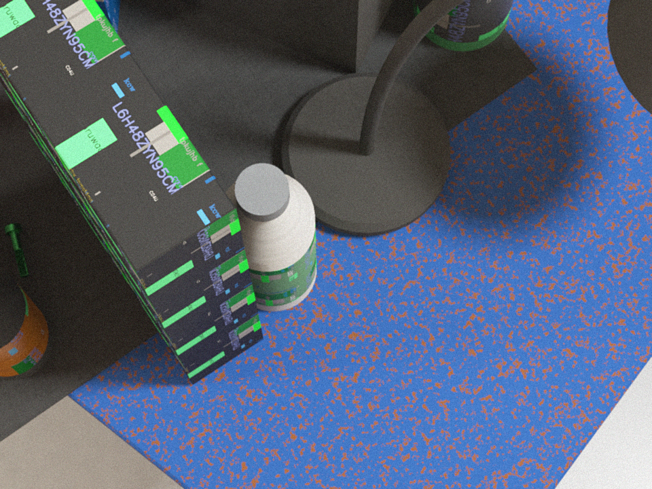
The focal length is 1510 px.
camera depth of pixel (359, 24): 95.9 cm
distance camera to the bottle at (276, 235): 85.7 cm
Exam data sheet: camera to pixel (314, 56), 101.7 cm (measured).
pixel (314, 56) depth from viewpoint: 101.7 cm
